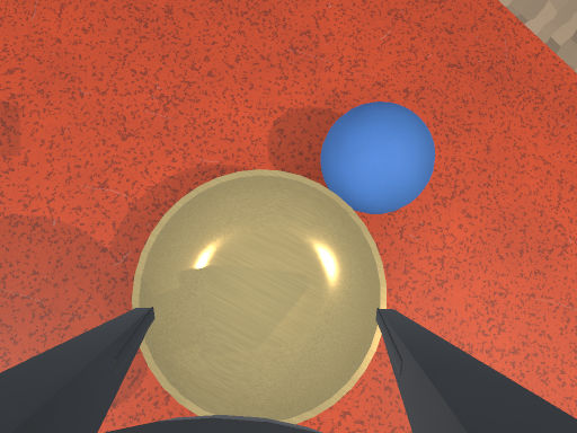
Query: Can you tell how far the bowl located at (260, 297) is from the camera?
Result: 0.176 m
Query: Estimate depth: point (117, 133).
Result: 0.189 m
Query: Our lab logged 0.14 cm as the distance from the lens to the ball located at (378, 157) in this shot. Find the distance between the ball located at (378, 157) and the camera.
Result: About 0.142 m, going by the photo. Is 0.14 cm a typo?
